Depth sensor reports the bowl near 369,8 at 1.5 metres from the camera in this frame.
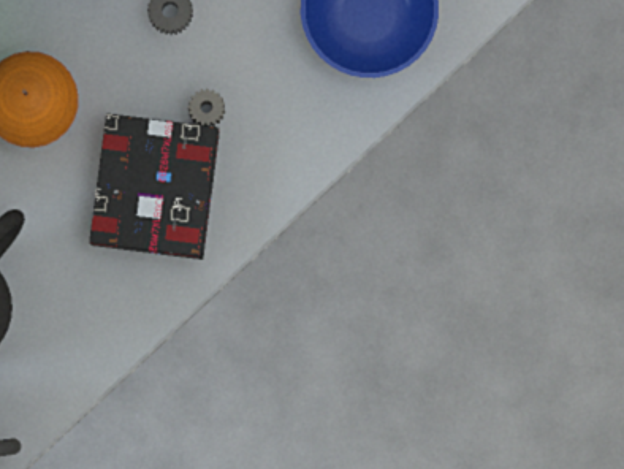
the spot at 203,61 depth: 1.5 metres
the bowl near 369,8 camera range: 1.5 metres
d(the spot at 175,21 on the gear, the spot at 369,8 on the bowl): 0.13 metres
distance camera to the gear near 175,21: 1.49 metres
